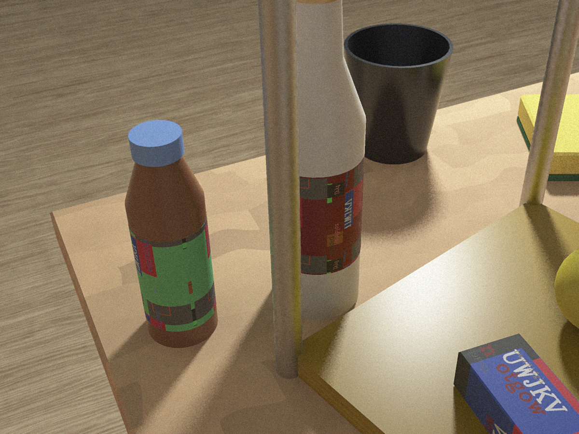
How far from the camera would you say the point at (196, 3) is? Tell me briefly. Estimated at 268.4 cm.
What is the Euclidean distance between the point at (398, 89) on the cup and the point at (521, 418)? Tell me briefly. Close to 30.6 cm.
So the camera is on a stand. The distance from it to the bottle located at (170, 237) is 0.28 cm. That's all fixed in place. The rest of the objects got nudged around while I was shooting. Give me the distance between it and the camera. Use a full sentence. About 44.1 cm, going by the photo. Is 0.28 cm a typo?
